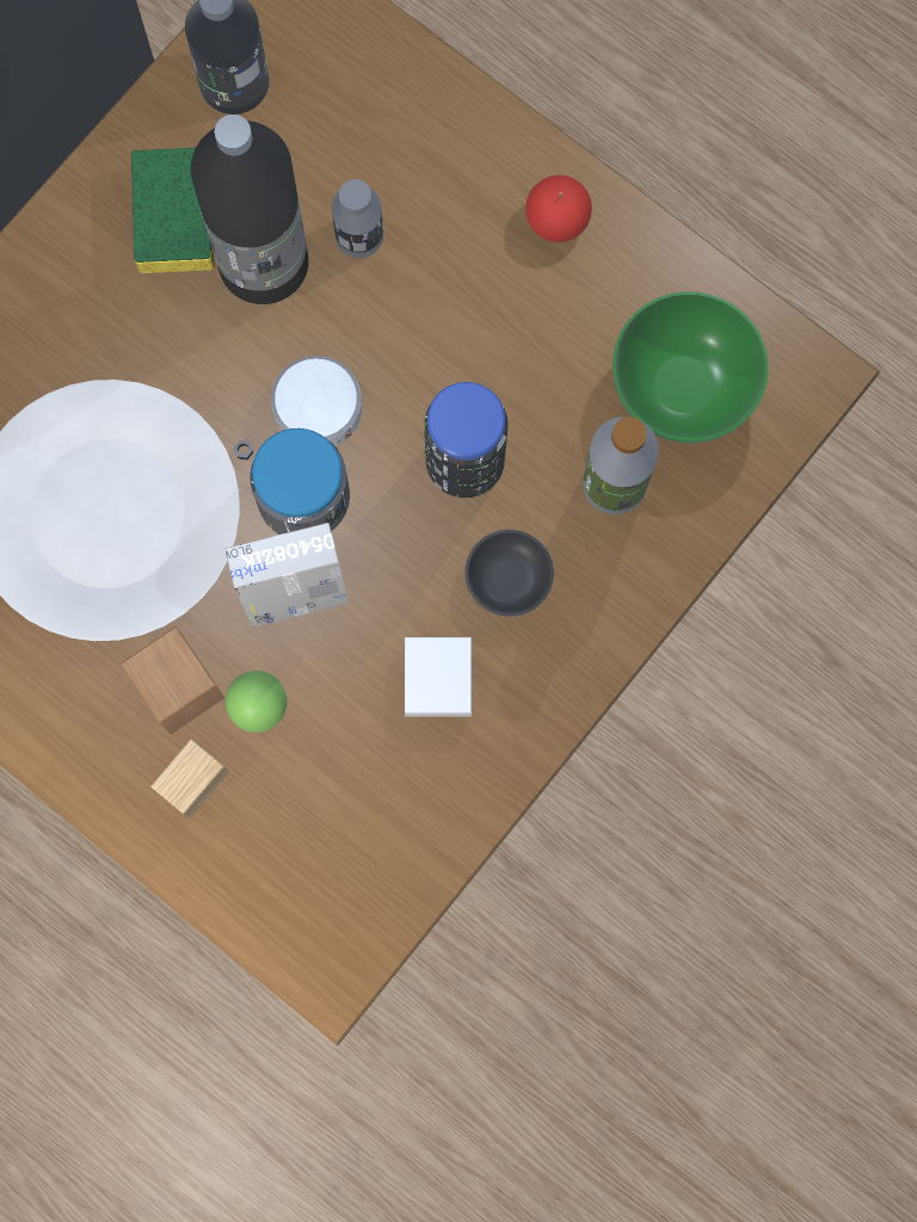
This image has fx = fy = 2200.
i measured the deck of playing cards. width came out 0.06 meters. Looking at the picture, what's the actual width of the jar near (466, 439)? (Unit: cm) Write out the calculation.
Depth ≈ 195.7 cm
Edges: (425, 439), (505, 439)
Apparent size = 505 − 425 = 80 px
Real size = depth × apparent size ÷ focal length = 195.7 × 80 ÷ 2200 = 7.1 cm
